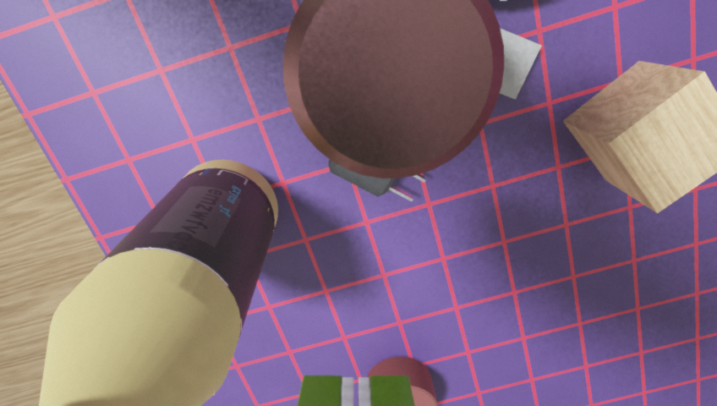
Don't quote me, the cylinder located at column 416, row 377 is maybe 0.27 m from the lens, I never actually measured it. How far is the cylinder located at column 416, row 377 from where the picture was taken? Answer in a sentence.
Its depth is about 0.29 m.

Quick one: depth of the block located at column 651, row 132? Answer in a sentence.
That's 0.203 m.

